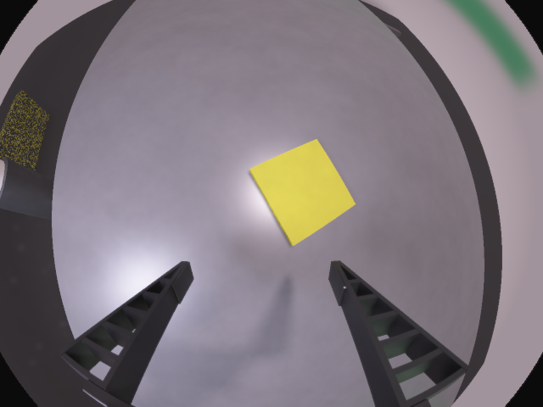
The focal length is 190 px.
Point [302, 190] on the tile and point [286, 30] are 28.9 centimeters apart.
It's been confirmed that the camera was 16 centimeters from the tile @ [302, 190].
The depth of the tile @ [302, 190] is 16 centimeters.
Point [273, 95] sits 18.1 centimeters from the camera.
